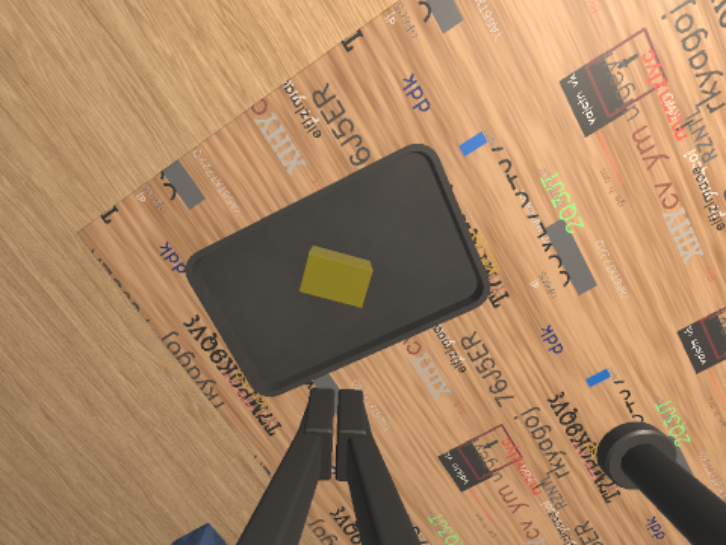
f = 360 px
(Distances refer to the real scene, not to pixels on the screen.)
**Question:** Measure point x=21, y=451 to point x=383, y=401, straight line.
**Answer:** 173.7 cm

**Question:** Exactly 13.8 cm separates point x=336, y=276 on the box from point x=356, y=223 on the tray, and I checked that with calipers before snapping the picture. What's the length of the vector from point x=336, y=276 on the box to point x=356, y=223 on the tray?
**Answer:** 13.8 cm

